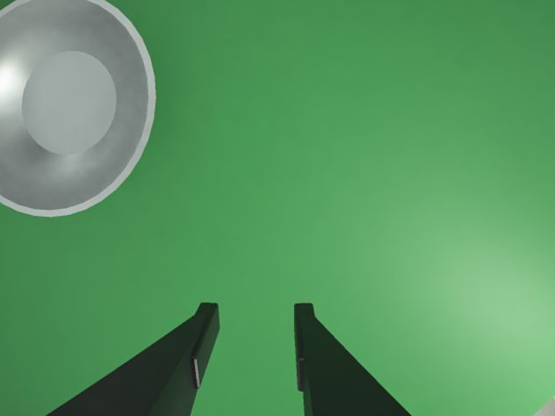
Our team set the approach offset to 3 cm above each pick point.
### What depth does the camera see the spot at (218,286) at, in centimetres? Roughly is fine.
Roughly 21 cm

